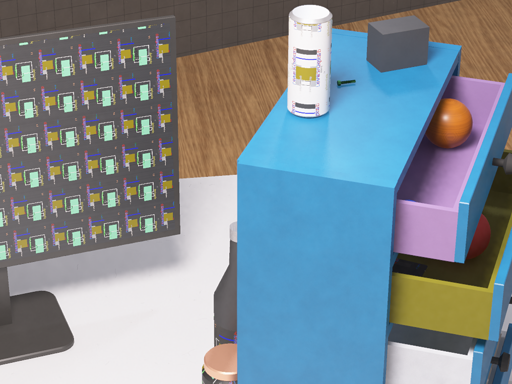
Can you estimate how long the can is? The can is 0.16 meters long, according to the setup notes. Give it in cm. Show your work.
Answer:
Real size = 16.0 cm (as stated)
So the length is 16.0 cm.
